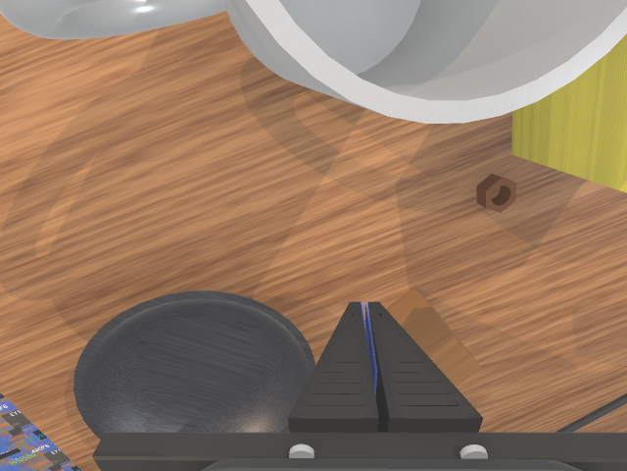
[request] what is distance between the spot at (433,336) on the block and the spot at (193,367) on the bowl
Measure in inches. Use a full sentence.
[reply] The segment joining the spot at (433,336) on the block and the spot at (193,367) on the bowl has a length of 3.9 inches.
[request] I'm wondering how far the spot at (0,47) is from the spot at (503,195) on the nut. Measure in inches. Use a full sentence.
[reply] Taking depth into account, the spot at (503,195) on the nut and the spot at (0,47) are 6.9 inches apart.
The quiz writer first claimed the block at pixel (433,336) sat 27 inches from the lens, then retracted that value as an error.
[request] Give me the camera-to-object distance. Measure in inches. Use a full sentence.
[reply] The scene depth at the block at pixel (433,336) is 5.6 inches.
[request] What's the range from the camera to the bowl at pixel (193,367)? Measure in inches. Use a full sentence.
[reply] The camera sees the bowl at pixel (193,367) at a depth of 6.3 inches.
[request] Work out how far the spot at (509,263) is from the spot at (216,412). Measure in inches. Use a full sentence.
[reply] Measured point to point, the spot at (509,263) and the spot at (216,412) are 5.9 inches apart.
